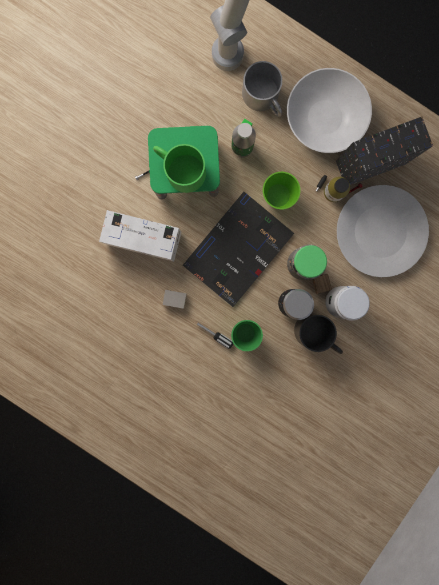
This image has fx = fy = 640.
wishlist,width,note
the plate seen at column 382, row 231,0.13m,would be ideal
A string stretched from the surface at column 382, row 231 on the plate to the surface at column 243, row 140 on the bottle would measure 0.39m.
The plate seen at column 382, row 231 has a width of 0.21m.
